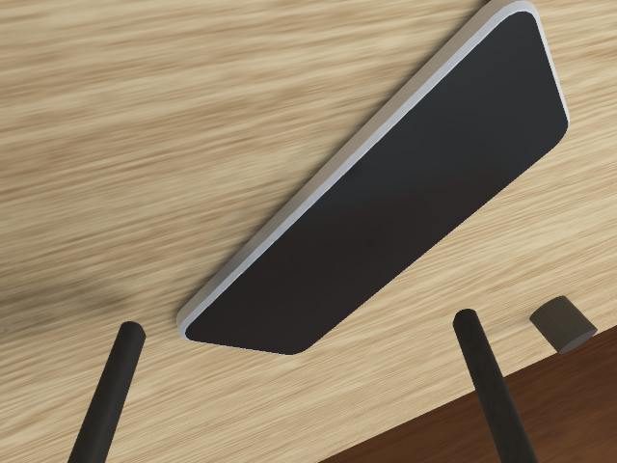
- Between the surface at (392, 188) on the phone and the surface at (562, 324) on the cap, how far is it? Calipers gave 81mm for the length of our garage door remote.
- 252mm
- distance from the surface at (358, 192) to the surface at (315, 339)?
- 89mm
